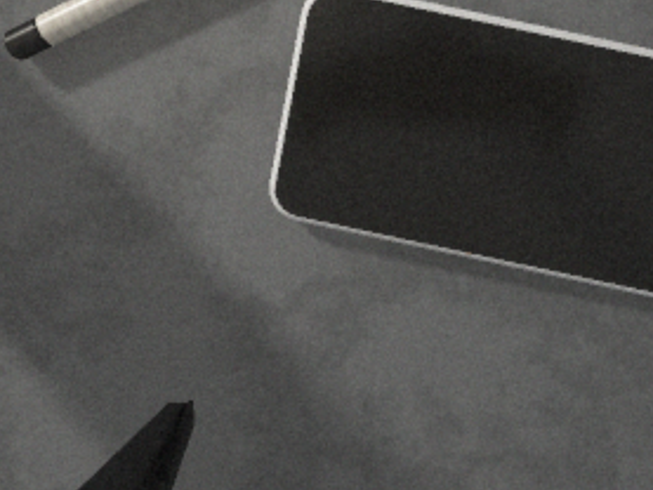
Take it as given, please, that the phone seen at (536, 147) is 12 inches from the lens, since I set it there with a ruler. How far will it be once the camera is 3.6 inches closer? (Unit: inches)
8.4 inches.

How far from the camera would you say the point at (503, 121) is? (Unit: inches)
11.9 inches.

